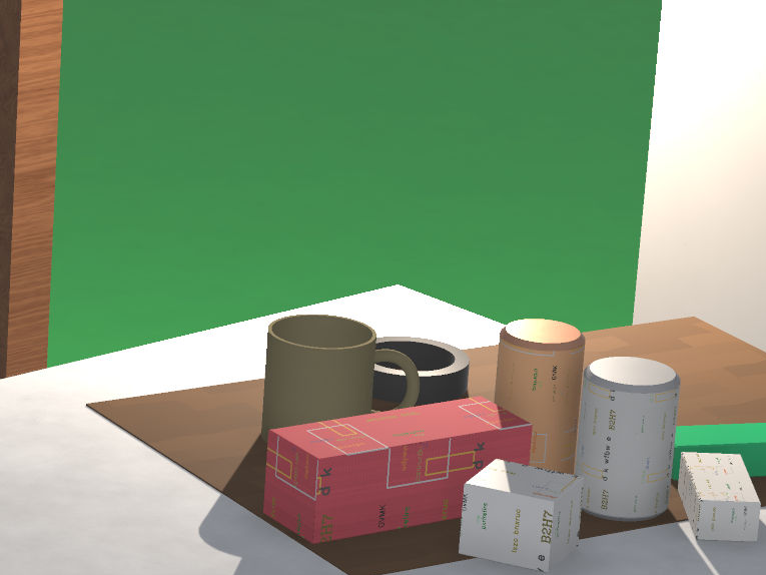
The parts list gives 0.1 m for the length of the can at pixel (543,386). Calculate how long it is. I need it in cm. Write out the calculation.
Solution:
True size = 10.0 cm (as stated)
So the length is 10.0 cm.
